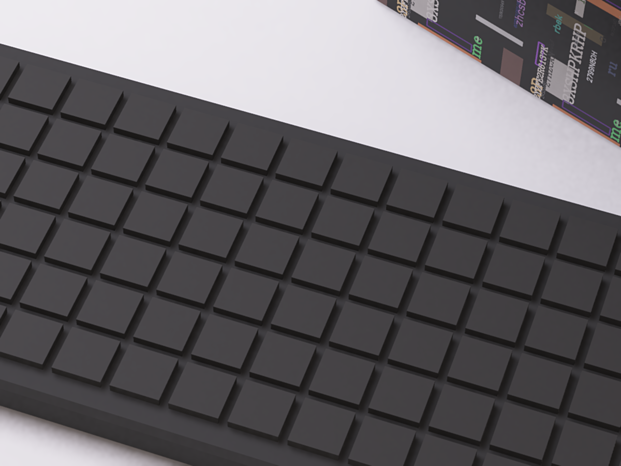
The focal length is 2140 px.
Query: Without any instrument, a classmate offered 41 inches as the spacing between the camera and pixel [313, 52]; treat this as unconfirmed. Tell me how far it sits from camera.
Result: 29.7 inches
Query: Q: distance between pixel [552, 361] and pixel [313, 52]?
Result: 6.3 inches
